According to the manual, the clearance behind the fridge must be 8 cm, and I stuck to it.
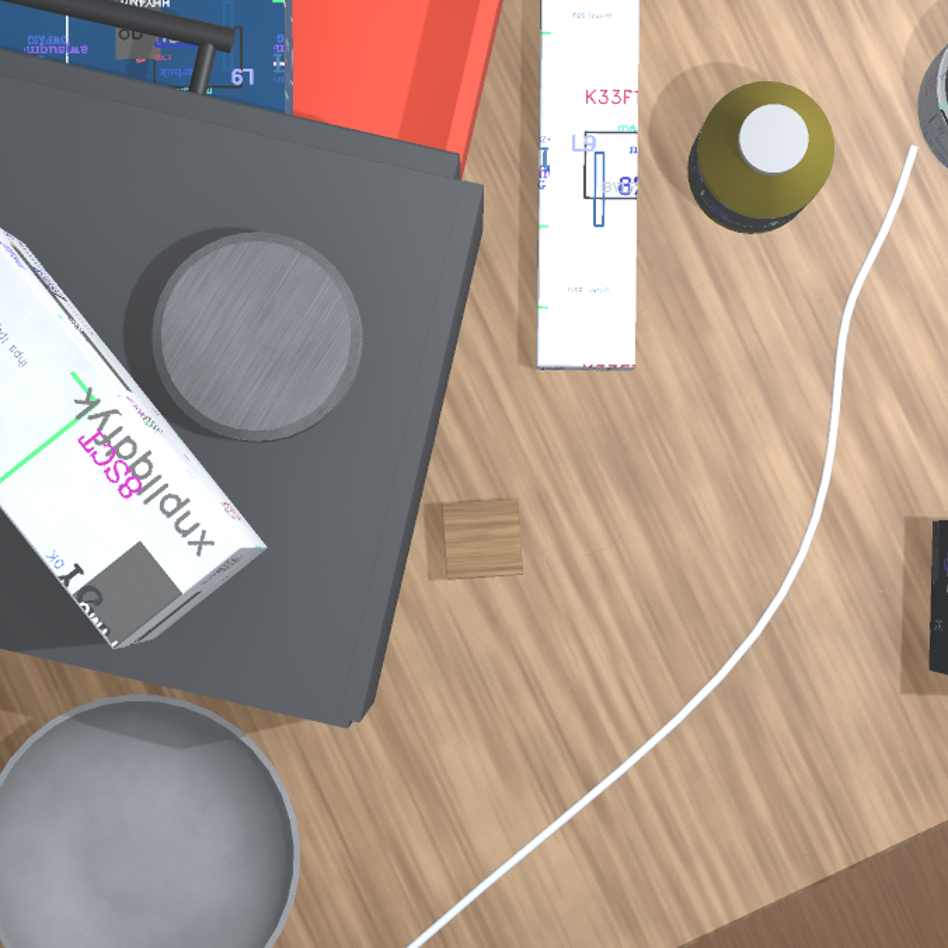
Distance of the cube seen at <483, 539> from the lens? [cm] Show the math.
Physical size ≈ 3.5 cm
Edges: (444, 542), (520, 536)
Apparent size = √((520 − 444)² + (542 − 536)²) = 76 px
Focal length ≈ 4270 px
Depth = focal length × physical size / apparent size = 4270 × 3.5 / 76 = 196.6 cm
